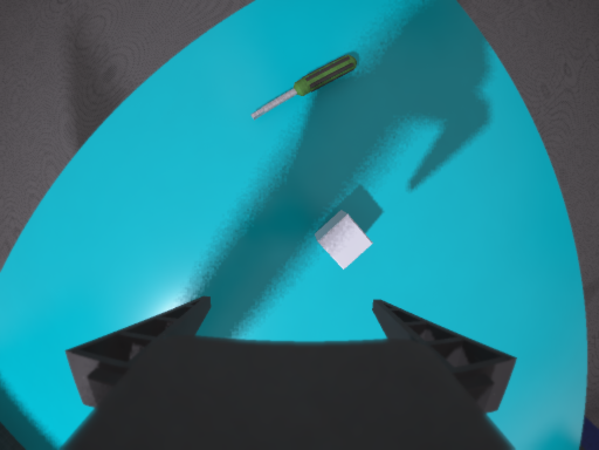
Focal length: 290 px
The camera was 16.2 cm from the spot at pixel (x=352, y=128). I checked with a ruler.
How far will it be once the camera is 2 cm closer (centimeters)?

14.2 cm.

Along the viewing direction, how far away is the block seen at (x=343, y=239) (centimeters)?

15 cm.

